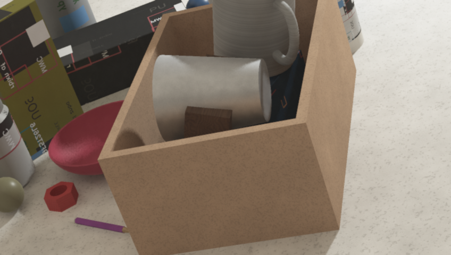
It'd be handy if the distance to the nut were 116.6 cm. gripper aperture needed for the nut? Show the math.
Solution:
Distance from the camera ≈ 118.0 cm
Endpoints: (46, 204), (75, 188)
Apparent span = √((75 − 46)² + (204 − 188)²) = 33 px
Focal length ≈ 1080 px
Actual span = distance from the camera × apparent span ÷ focal length = 118.0 × 33 ÷ 1080 = 3.6 cm
